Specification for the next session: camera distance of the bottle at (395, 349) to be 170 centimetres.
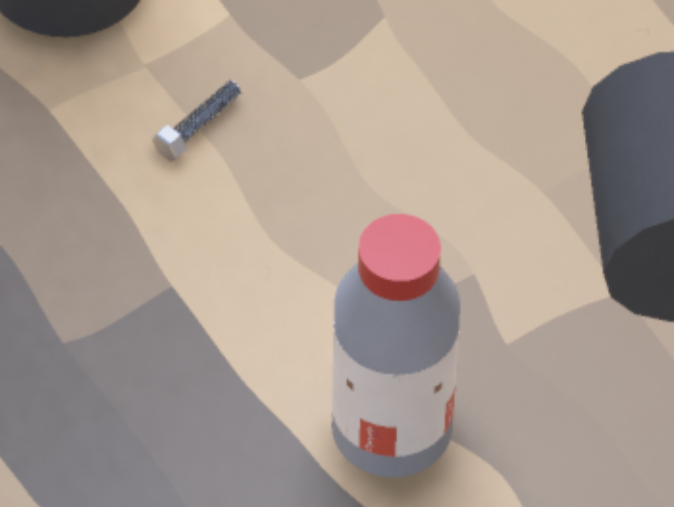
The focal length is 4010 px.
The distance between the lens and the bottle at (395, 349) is 148 centimetres.
